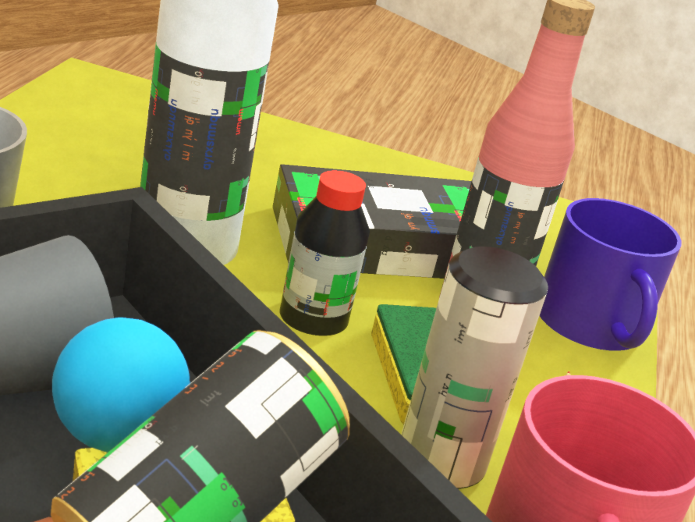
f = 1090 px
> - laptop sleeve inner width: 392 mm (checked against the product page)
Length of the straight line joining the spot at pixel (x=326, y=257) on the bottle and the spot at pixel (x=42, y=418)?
205 mm
